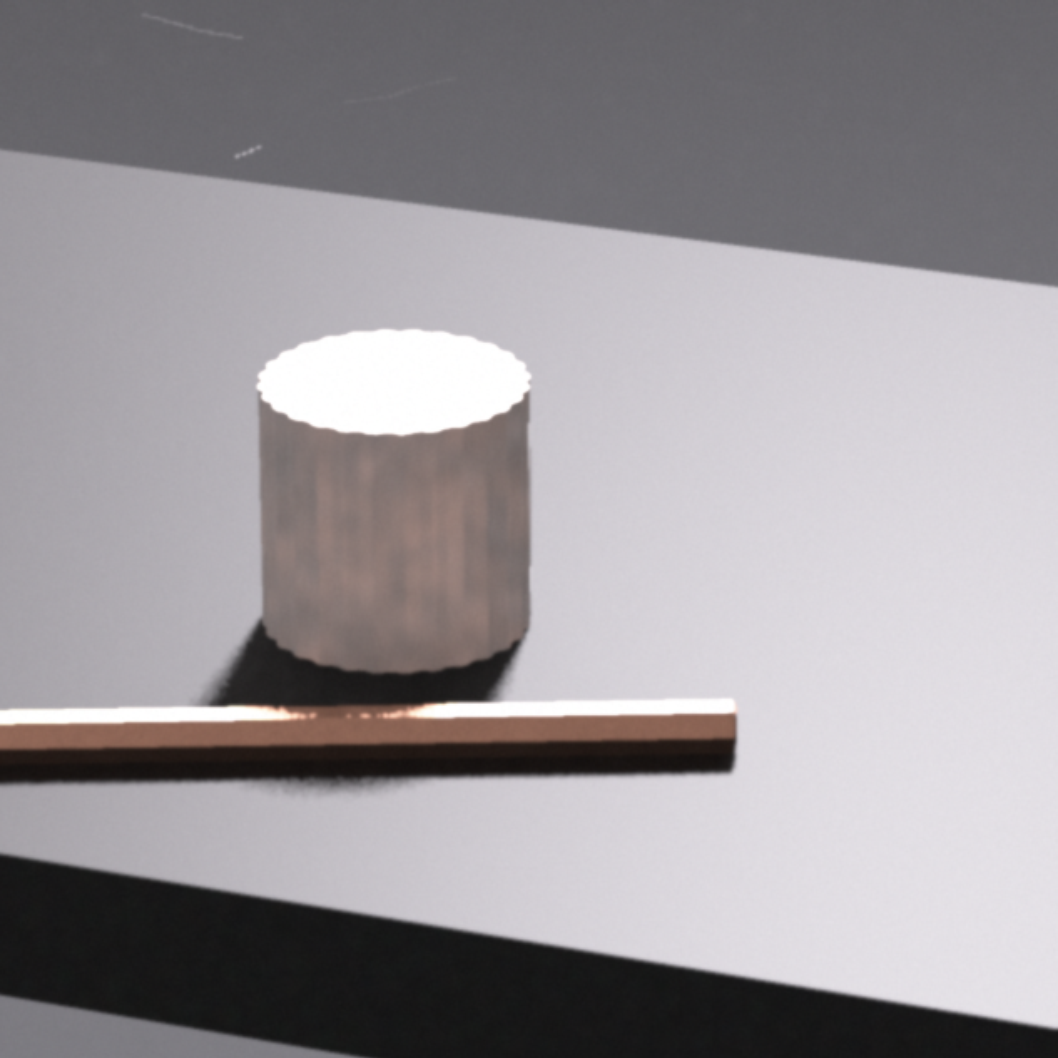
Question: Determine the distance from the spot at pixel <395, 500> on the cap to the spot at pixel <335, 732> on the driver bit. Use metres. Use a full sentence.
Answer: A straight line from the spot at pixel <395, 500> on the cap to the spot at pixel <335, 732> on the driver bit would be 0.026m long.

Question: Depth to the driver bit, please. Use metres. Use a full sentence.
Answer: The depth at the driver bit is 0.817m.

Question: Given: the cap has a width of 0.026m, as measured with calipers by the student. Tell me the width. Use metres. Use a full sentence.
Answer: Measured across, the cap comes to 0.026m.

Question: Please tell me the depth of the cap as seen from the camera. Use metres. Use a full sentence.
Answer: The range from the camera to the cap is 0.835m.

